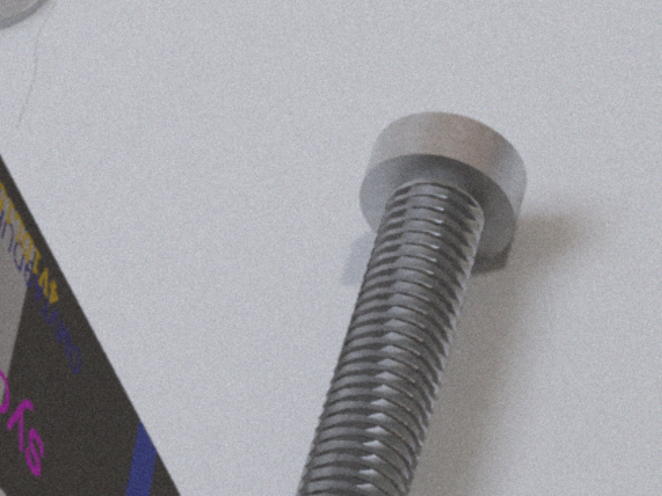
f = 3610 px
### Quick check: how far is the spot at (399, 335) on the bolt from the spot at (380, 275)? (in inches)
I'd say 0.6 in.

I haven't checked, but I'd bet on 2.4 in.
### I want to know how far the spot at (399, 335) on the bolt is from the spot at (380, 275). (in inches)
Around 0.6 in, point to point.

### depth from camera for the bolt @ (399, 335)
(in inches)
Estimated at 20.9 in.

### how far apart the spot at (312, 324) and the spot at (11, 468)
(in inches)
I'd say 8.4 in.

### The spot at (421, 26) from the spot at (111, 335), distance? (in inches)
Just about 3.1 in.

